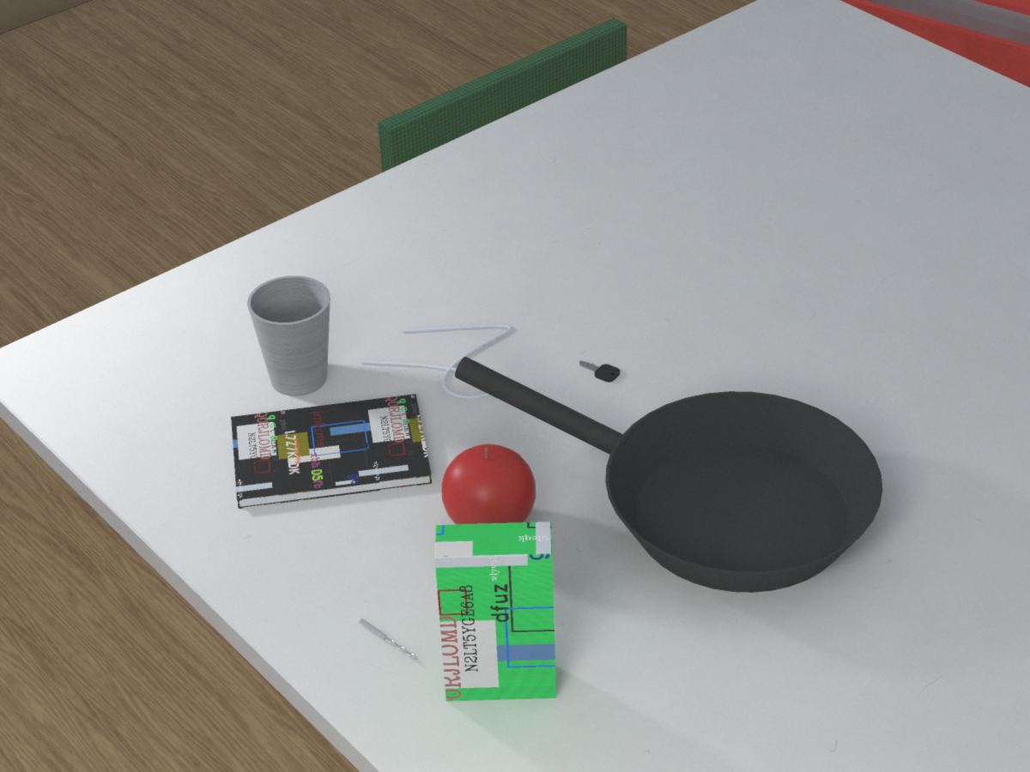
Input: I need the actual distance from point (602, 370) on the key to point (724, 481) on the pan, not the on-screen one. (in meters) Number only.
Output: 0.2
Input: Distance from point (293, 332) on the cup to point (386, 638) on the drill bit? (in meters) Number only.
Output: 0.34
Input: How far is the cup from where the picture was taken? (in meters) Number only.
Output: 1.82
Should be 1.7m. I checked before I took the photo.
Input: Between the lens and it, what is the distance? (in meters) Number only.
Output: 1.7
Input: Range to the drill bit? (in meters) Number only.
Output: 1.51
